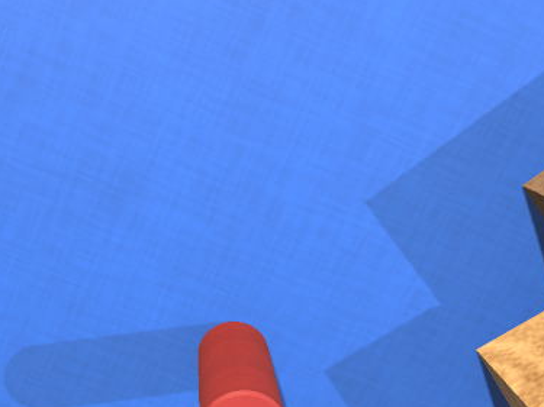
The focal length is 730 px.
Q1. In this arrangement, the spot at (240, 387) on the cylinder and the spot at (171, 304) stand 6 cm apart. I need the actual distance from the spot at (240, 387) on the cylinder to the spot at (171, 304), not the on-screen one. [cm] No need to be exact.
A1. 6

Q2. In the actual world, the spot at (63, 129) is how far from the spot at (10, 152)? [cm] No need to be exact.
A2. 2

